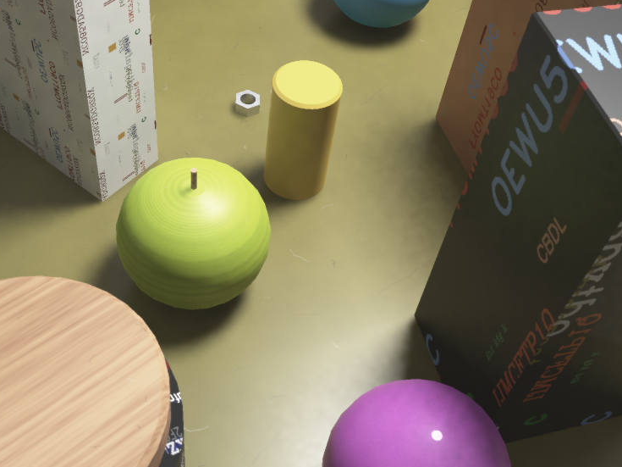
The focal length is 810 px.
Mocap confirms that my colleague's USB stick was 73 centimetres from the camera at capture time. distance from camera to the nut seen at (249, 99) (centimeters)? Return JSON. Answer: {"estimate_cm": 44.1}
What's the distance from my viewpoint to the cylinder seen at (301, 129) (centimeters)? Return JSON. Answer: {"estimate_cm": 36.4}
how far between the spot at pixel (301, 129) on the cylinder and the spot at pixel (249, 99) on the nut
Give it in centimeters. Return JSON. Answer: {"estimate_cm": 8.7}
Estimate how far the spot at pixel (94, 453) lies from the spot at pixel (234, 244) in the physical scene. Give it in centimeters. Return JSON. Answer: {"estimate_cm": 13.2}
